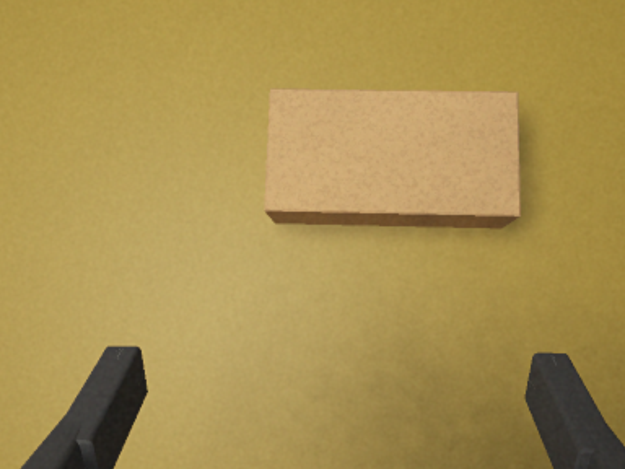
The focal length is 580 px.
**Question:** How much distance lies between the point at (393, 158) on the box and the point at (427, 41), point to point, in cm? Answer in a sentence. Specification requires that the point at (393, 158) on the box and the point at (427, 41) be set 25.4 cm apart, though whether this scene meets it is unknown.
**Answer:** Going straight from the point at (393, 158) on the box to the point at (427, 41) covers 8.2 cm.

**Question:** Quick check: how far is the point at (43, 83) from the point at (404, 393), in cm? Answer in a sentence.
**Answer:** As the crow flies, the point at (43, 83) to the point at (404, 393) is 23.9 cm.

